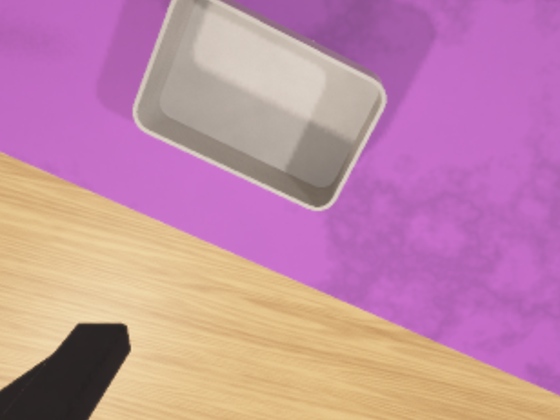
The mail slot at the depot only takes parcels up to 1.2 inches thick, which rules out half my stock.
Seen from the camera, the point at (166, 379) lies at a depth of 17.5 inches.
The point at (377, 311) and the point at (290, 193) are 5.1 inches apart.
